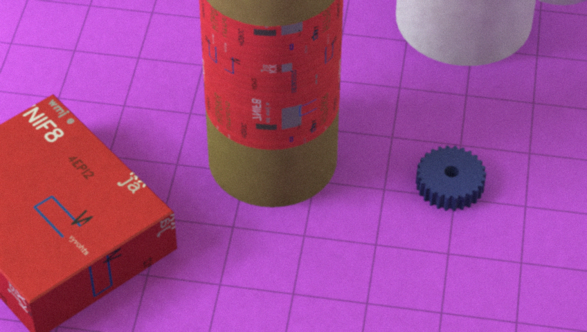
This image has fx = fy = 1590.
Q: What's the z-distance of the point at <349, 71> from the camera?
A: Roughly 0.775m
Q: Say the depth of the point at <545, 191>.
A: Roughly 0.727m
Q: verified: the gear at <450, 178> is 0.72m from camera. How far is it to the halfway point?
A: 0.36m
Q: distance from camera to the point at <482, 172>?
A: Roughly 0.722m
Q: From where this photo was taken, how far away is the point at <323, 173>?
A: Roughly 0.72m
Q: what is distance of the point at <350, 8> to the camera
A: Roughly 0.804m
